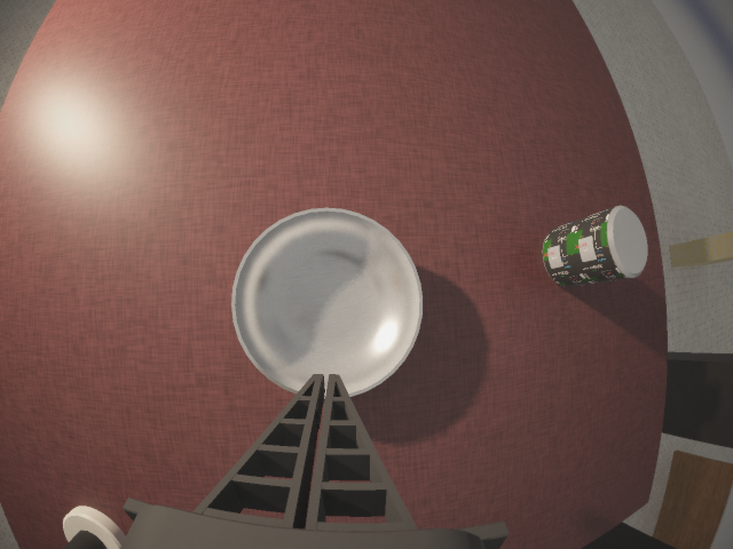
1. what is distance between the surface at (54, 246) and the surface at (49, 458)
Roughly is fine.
24 cm.
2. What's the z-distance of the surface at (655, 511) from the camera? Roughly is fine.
130 cm.
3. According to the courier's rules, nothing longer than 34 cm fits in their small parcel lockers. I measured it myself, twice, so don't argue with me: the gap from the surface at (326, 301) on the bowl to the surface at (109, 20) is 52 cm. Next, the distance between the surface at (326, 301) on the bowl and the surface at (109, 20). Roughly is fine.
52 cm.
